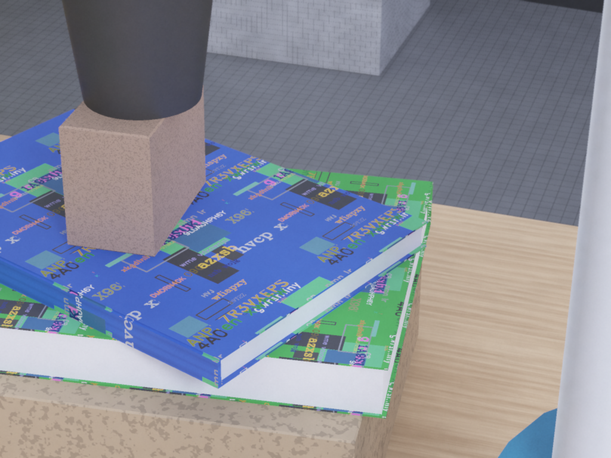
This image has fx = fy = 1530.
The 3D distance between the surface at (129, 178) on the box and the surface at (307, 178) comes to 11.5 cm.
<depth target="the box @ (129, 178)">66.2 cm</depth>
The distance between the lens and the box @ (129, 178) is 66.2 cm.
